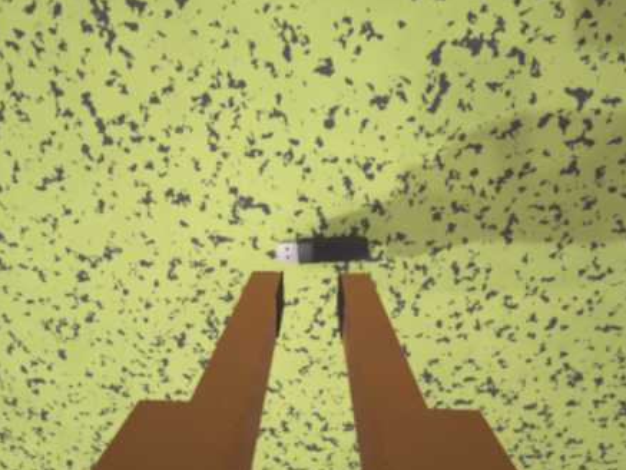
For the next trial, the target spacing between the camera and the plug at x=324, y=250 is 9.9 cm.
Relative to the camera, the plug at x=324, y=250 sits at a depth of 16.3 cm.
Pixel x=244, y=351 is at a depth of 7.8 cm.
